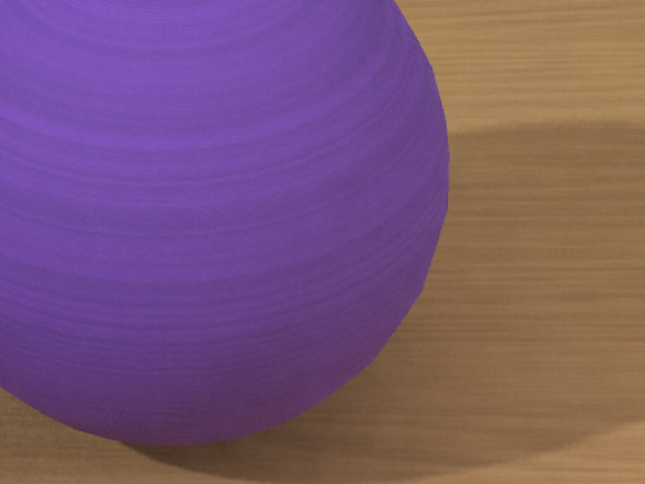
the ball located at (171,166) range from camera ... 15.3 inches
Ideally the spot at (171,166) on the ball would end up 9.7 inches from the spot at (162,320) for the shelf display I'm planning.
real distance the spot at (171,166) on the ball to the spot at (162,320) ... 0.7 inches
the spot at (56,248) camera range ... 15.4 inches
